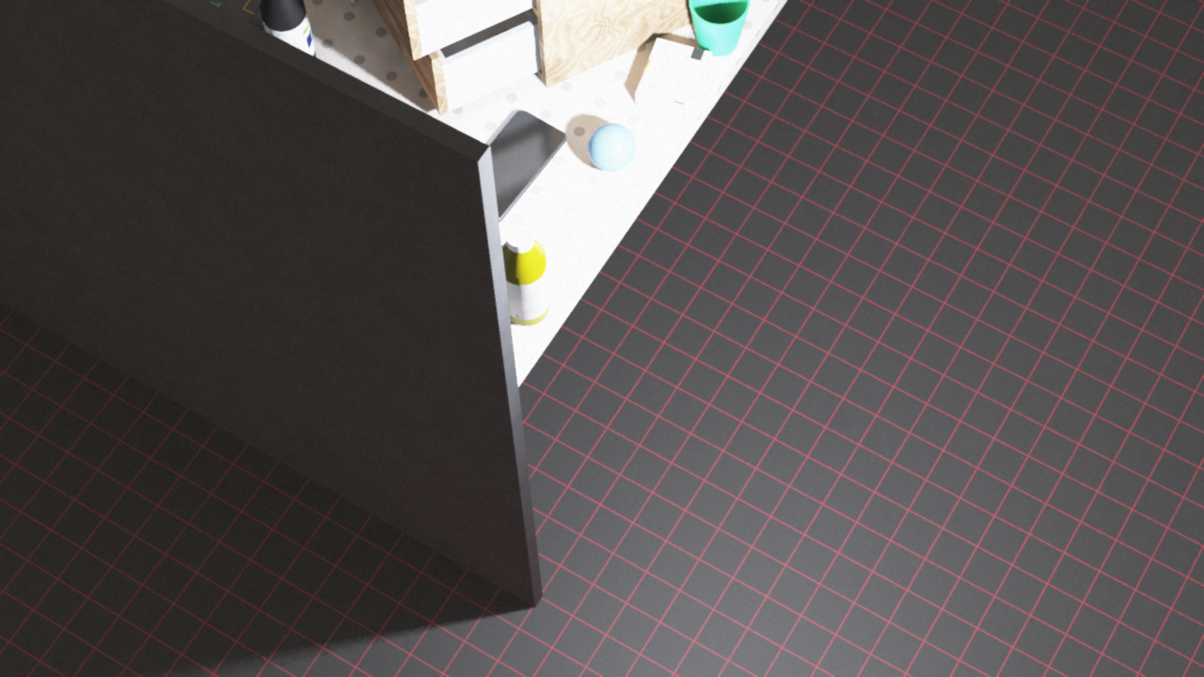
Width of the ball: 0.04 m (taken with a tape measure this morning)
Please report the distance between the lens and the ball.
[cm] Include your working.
Actual span = 4.0 cm (from the question)
Edge pixels: (588, 147), (636, 147)
Span in the image = 636 - 588 = 48 px
Focal length: about 2120 px
Depth = focal length * actual span / span in the image = 2120 * 4.0 / 48 = 176.7 cm
